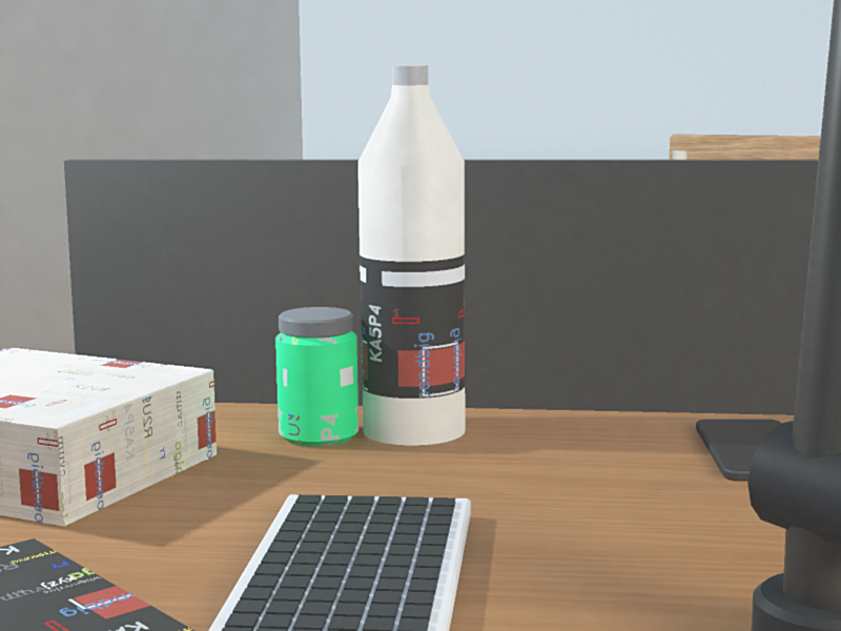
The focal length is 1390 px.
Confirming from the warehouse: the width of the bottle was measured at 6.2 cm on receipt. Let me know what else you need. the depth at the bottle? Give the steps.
Real size = 6.2 cm (from the question)
Edges: (360, 255), (464, 255)
Size in pixels = 464 - 360 = 104 px
Distance from the camera = focal length × real size / size in pixels = 1390 × 6.2 / 104 = 82.9 cm
